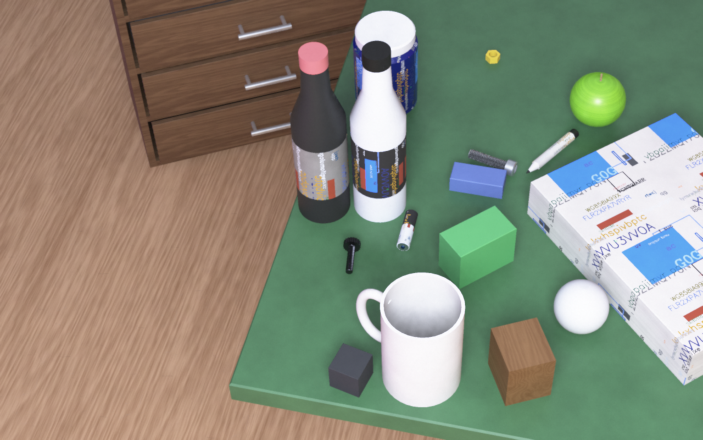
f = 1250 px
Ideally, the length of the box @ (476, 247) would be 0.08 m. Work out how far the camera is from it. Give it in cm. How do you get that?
True span ~ 9.4 cm
Endpoints: (439, 266), (514, 227)
Apparent span = sqrt((514 - 439)**2 + (266 - 227)**2) = 85 px
Depth = focal length * true span / apparent span = 1250 * 9.4 / 85 = 138.2 cm
